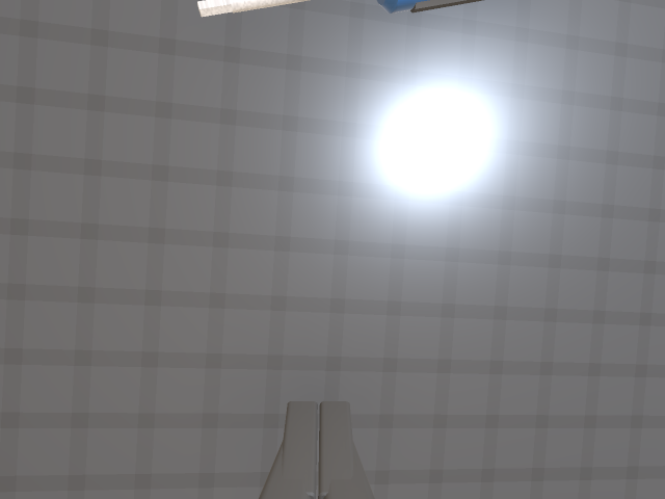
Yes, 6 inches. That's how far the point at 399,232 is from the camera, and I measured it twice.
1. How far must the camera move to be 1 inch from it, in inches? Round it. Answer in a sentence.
That would be 5 inches.
